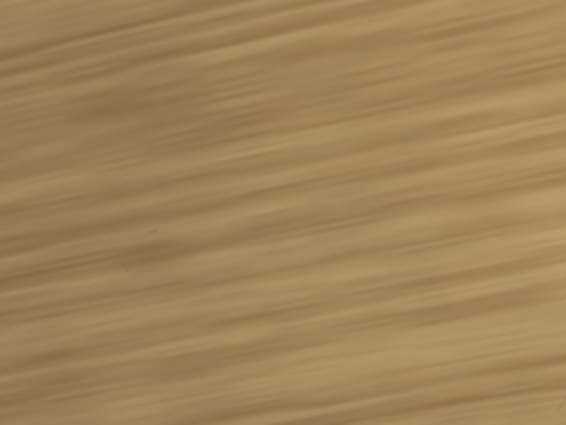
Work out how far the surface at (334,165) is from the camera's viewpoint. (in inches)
13.1
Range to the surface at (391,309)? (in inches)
13.8
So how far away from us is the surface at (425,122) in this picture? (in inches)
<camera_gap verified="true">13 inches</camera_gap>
13
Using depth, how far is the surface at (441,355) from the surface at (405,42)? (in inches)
5.1
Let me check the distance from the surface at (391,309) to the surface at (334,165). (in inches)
2.5
